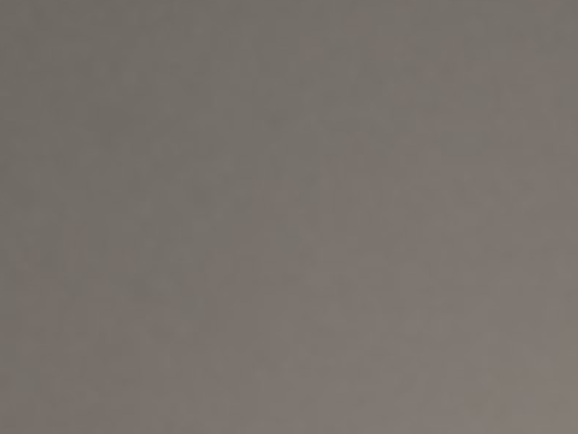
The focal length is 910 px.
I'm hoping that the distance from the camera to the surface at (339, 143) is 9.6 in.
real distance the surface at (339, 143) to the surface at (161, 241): 1.5 in
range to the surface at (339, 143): 6.3 in
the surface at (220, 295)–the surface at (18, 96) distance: 2 in
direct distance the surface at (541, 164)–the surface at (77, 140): 3.3 in
